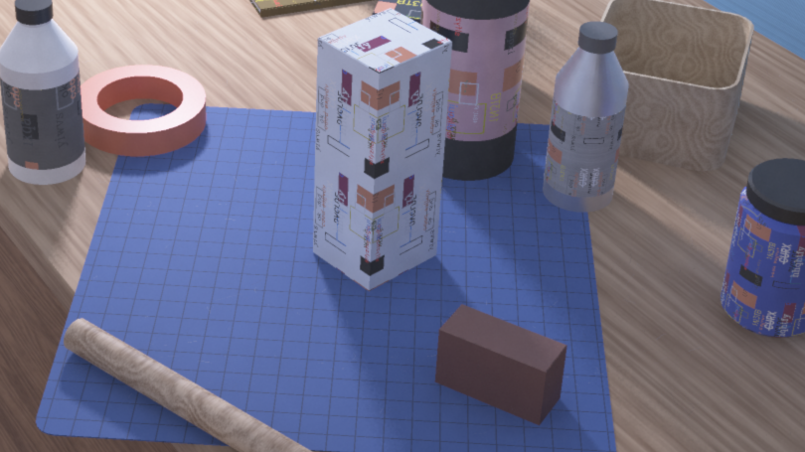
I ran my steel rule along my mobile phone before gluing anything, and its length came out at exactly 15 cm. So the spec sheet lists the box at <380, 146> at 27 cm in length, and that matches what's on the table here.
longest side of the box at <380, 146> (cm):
27
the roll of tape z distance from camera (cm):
177
